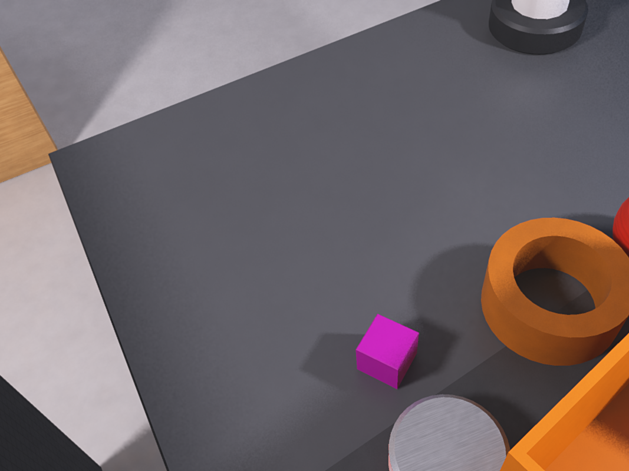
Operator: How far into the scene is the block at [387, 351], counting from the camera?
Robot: Roughly 0.502 metres
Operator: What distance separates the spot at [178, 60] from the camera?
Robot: Roughly 2.094 metres
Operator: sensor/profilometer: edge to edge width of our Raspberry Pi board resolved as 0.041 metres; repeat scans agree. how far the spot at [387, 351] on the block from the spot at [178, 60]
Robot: Roughly 1.792 metres
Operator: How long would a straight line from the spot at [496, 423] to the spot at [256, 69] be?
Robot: Roughly 1.733 metres
